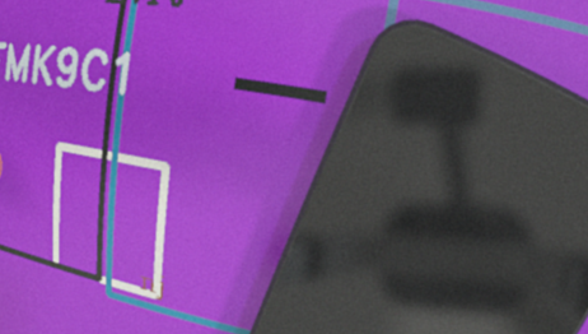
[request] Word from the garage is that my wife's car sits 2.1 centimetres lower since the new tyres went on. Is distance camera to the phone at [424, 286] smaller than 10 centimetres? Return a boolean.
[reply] false
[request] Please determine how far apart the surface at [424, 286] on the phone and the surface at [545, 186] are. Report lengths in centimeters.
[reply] 4
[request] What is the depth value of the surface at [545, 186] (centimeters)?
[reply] 11
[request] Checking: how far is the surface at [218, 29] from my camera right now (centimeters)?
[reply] 14
